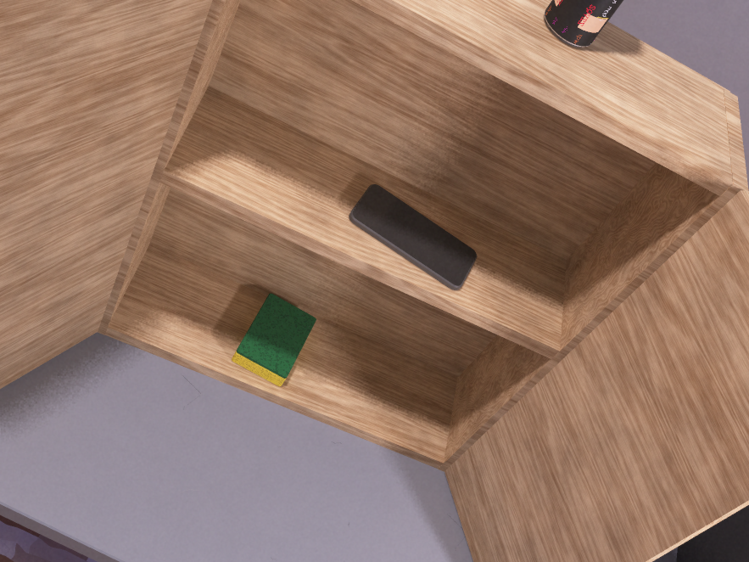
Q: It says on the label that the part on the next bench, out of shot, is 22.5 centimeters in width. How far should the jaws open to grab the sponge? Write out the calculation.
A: Depth ≈ 122.7 cm
Endpoints: (250, 326), (298, 353)
Span in pixels = √((298 - 250)² + (353 - 326)²) = 55 px
Focal length ≈ 930 px
True span = depth × span in pixels / focal length = 122.7 × 55 / 930 = 7.3 cm
